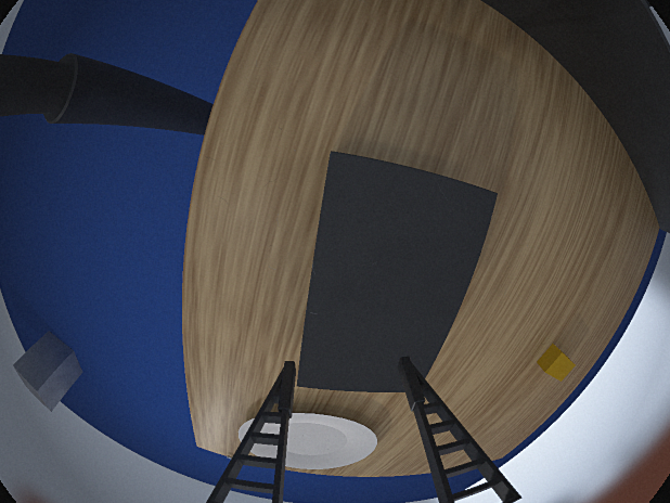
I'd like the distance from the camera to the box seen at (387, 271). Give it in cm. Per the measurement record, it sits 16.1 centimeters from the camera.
16.1
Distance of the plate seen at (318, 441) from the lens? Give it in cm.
32.4
